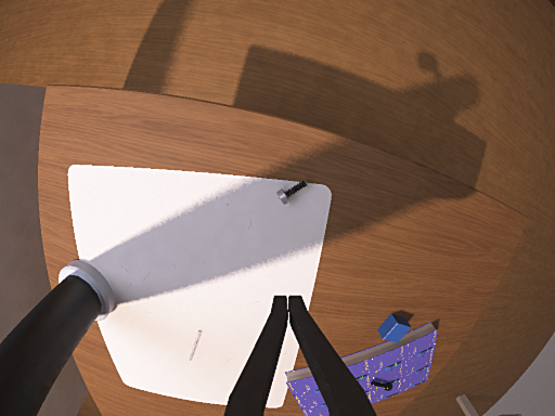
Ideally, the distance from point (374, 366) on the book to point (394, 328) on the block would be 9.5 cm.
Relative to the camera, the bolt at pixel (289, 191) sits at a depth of 23.6 cm.
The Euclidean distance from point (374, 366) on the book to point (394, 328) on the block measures 8.4 cm.
